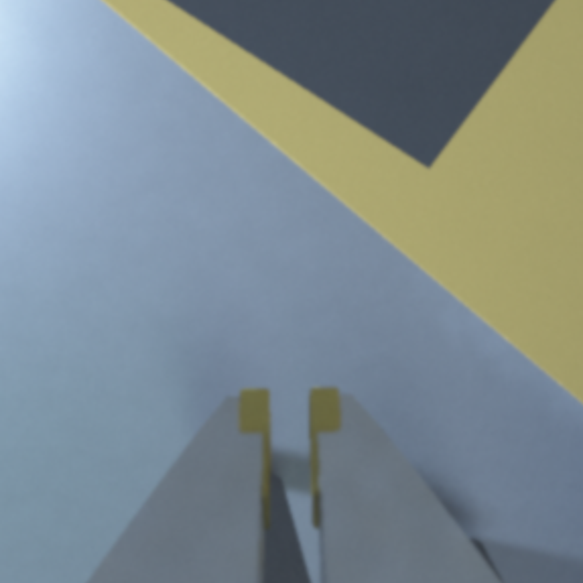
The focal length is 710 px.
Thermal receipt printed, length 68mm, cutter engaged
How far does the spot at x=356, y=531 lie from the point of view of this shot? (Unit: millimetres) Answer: 105mm
